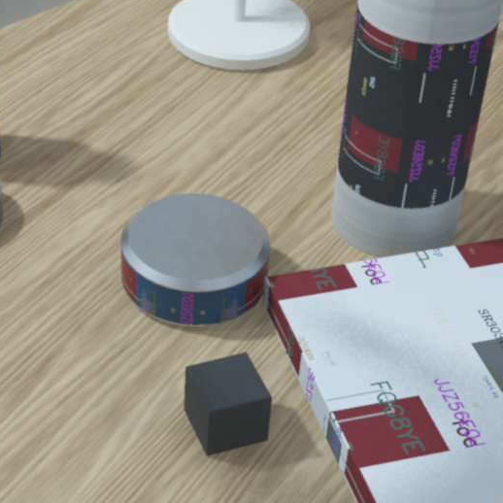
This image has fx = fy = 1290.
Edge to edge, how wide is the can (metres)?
About 0.082 m.

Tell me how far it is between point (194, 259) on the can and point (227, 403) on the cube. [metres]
About 0.107 m.

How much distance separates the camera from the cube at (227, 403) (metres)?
About 0.634 m.

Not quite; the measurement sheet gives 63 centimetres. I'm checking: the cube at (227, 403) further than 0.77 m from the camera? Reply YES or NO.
NO.

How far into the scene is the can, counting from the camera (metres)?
About 0.711 m.

